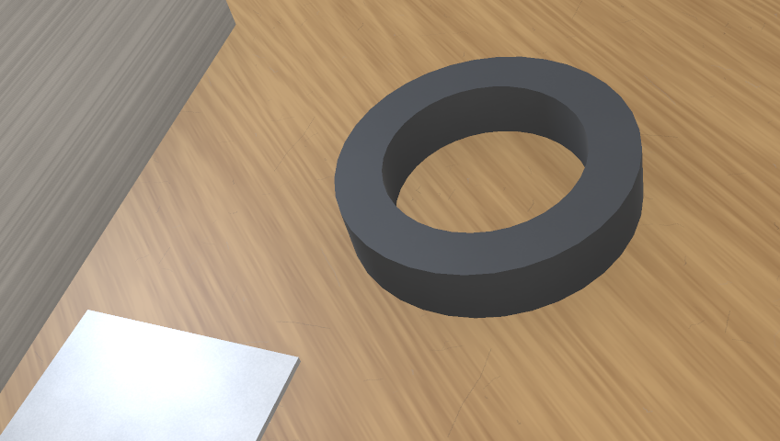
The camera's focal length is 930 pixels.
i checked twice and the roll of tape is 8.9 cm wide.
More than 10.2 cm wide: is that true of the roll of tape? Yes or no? no
